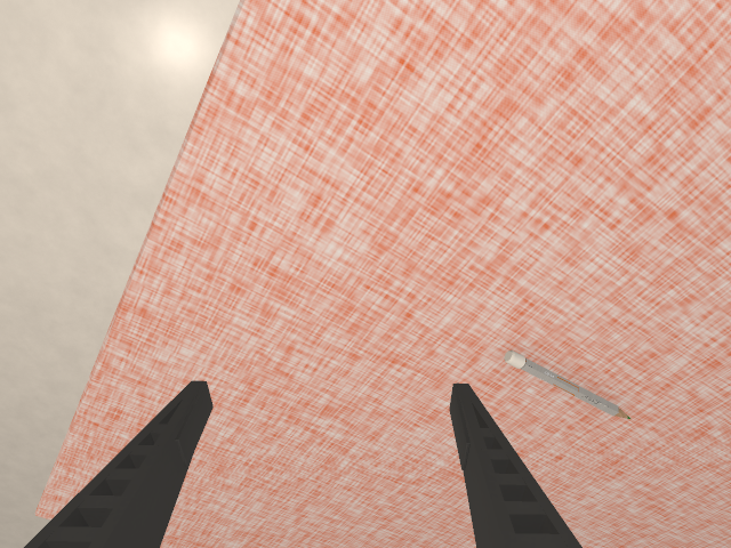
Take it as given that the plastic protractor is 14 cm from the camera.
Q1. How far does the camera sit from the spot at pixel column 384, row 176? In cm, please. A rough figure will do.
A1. 17 cm or so.

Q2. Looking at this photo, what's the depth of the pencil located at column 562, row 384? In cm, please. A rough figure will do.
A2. Around 23 cm.

